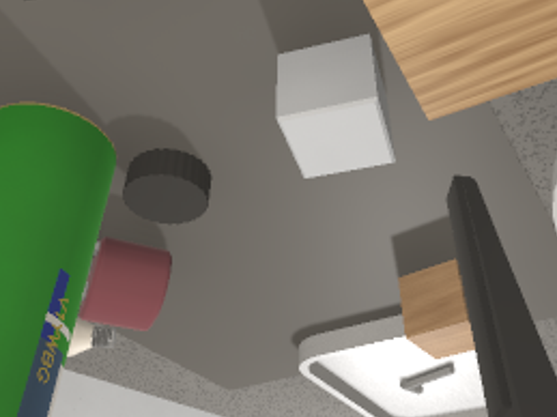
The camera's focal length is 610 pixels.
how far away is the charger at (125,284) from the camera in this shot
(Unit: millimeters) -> 286
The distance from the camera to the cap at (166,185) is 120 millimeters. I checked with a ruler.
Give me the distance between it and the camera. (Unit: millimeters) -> 120
